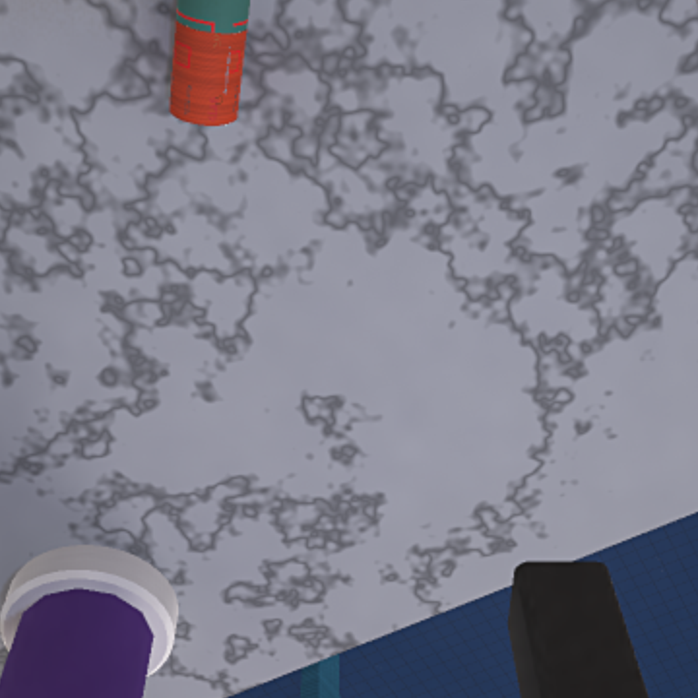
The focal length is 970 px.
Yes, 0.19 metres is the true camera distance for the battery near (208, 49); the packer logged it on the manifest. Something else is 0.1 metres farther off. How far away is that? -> 0.29 metres
